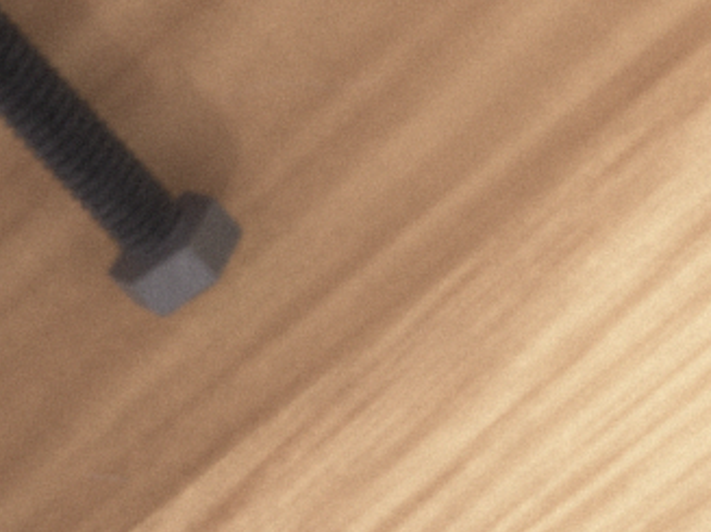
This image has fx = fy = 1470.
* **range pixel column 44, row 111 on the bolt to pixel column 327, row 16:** 2.2 centimetres
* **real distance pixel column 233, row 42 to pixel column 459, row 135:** 1.9 centimetres
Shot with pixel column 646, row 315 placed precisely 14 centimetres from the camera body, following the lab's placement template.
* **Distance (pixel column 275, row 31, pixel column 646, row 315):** 4.6 centimetres
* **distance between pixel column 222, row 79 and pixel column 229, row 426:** 3.5 centimetres
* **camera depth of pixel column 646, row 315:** 14 centimetres
